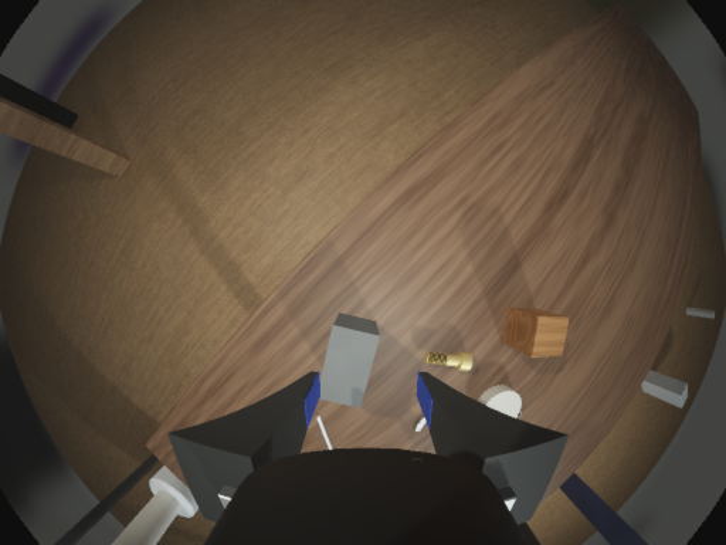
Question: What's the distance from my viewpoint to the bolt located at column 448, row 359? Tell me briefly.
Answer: Maybe 223 millimeters.

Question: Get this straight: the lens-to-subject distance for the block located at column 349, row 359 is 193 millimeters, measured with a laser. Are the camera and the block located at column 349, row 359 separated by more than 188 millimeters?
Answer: yep

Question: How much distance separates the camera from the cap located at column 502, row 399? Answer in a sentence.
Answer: It's 233 millimeters away.

